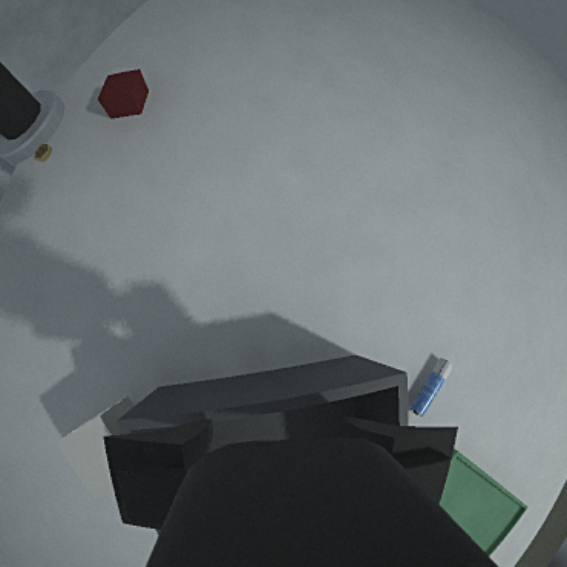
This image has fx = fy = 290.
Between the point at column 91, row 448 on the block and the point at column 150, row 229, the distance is 0.16 meters.
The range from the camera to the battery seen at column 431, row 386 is 0.2 meters.
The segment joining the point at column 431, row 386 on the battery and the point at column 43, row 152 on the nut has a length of 0.41 meters.
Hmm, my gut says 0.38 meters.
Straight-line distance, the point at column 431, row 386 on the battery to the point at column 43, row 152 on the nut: 0.41 meters.
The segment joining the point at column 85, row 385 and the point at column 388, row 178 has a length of 0.31 meters.
